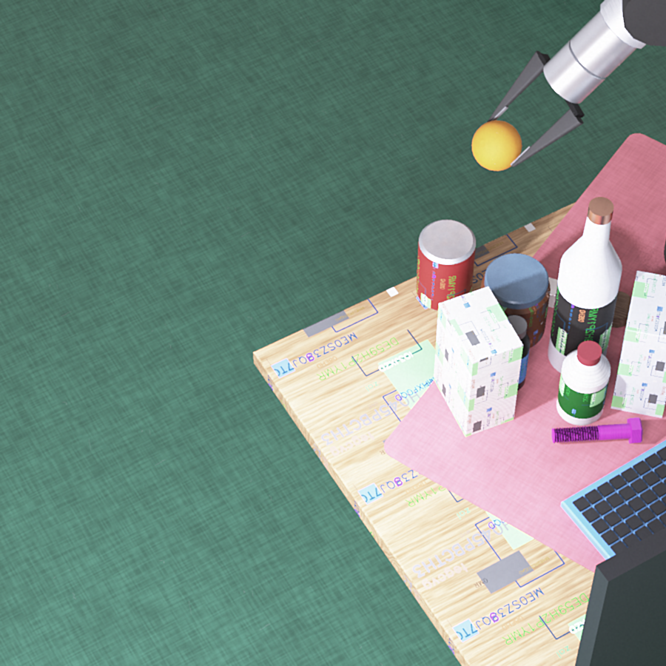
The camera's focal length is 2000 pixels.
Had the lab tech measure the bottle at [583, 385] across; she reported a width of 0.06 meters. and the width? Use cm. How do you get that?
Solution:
Physical size = 6.0 cm (your figure)
No estimate is needed, so the answer is 6.0 cm.
